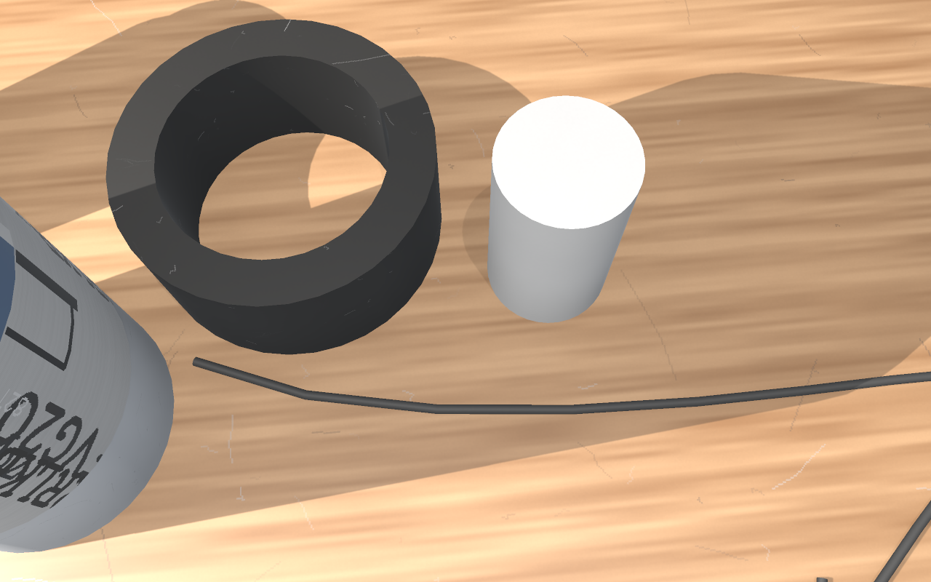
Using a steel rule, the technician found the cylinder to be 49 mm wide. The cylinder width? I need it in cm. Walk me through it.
Real size = 4.9 cm (as stated)
There's nothing to calculate: the width is 4.9 cm.
